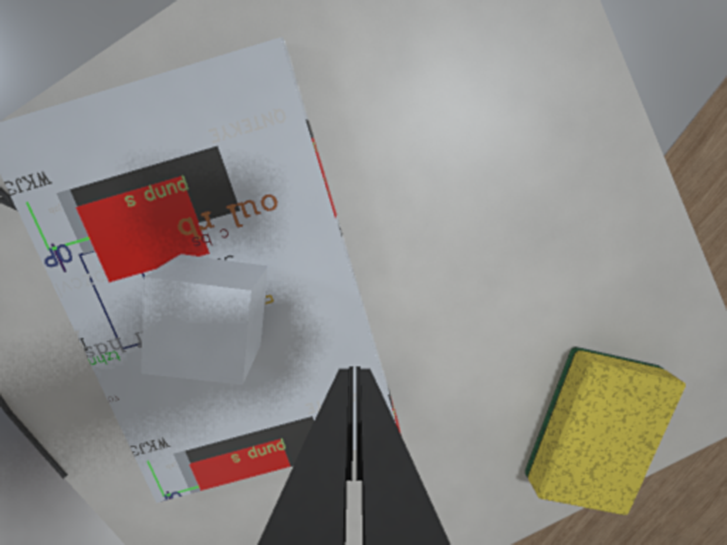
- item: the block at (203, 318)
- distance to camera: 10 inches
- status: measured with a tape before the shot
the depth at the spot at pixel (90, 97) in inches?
It's 11 inches away.

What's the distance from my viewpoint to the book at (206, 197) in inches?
The camera is 12 inches from the book at (206, 197).

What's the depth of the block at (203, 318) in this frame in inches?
That's 10 inches.

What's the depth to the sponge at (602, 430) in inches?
13 inches.

